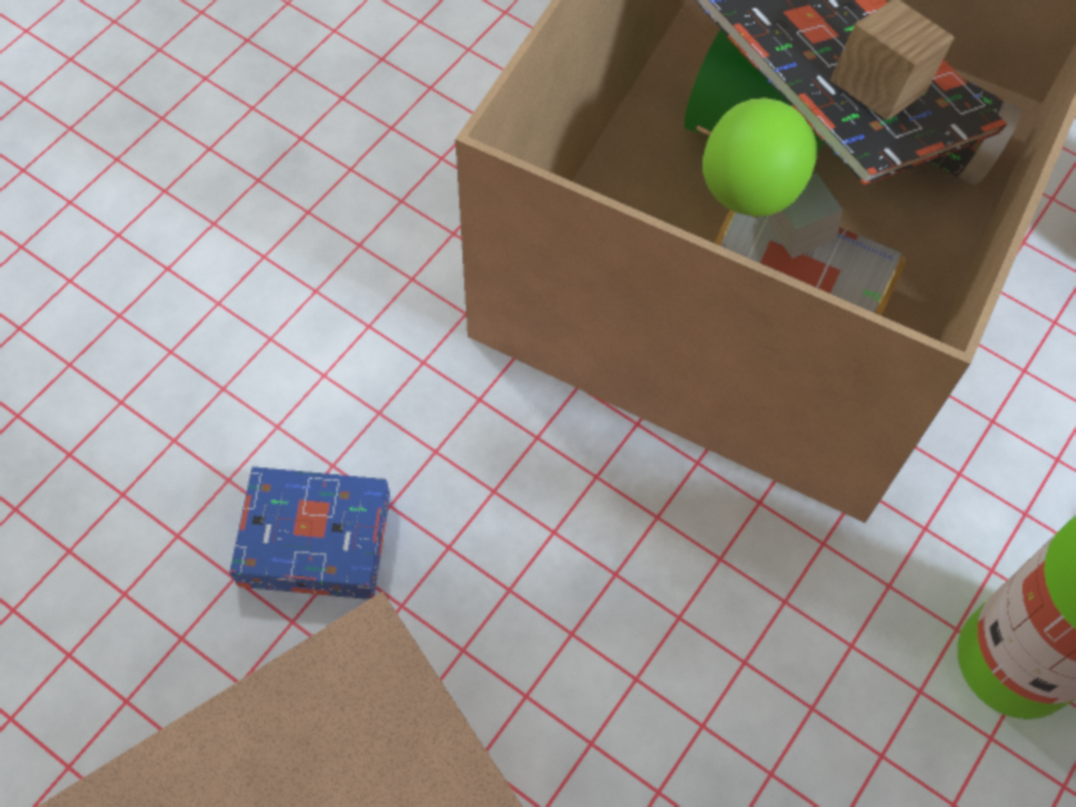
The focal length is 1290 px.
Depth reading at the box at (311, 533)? I'd estimate 81.3 cm.
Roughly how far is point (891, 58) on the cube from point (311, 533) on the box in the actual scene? I'd say 46 cm.
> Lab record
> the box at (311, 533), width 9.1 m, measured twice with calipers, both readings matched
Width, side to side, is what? About 9.1 cm, going by the photo. Is 9.1 m a typo?
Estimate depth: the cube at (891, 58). Roughly 77.8 cm from the viewpoint.
